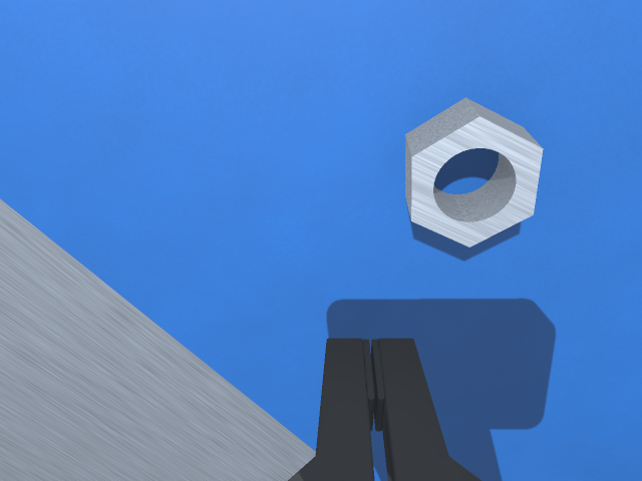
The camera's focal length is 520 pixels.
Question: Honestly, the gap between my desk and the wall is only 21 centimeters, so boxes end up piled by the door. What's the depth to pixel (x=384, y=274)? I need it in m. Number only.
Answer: 0.135

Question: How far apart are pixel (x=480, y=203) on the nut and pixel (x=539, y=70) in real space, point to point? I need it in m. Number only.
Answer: 0.03

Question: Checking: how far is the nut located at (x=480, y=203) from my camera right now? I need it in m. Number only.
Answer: 0.116

